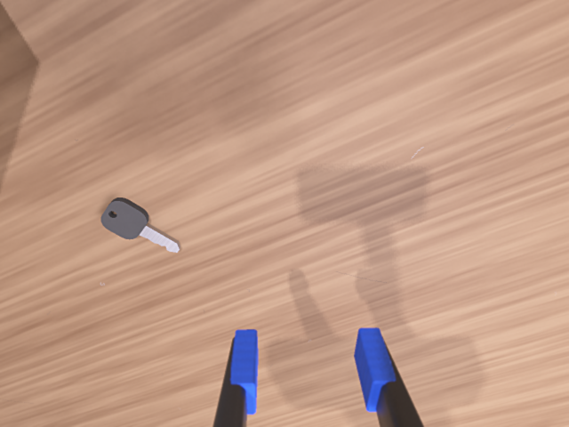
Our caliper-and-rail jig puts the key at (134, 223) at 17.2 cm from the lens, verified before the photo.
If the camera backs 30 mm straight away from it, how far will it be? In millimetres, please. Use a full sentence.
That would be 202 mm.
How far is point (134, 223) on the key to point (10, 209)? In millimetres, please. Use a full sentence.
From point (134, 223) on the key to point (10, 209) it is 61 mm.
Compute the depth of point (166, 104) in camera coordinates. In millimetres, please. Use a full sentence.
Along the camera's viewing axis, point (166, 104) is 147 mm out.
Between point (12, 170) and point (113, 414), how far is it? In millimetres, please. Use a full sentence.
Going straight from point (113, 414) to point (12, 170) covers 199 mm.
